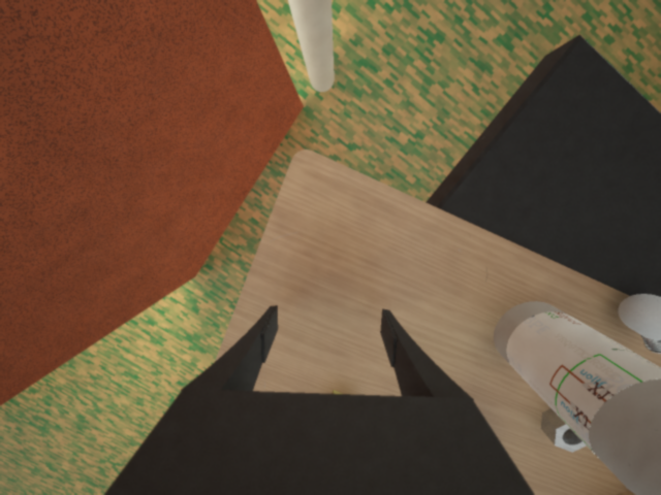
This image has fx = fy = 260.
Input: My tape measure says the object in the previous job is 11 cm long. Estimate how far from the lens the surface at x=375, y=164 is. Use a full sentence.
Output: Seen from the camera, the surface at x=375, y=164 lies at a depth of 104.2 cm.
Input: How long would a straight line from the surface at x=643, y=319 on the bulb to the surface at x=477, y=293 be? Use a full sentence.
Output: The segment joining the surface at x=643, y=319 on the bulb and the surface at x=477, y=293 has a length of 9.1 cm.
